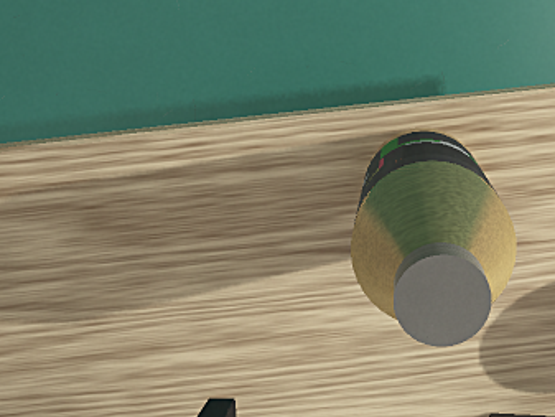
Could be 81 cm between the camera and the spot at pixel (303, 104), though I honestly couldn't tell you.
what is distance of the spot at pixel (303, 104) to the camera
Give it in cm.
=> 100.8 cm
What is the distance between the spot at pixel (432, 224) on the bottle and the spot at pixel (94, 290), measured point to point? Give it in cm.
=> 24.4 cm
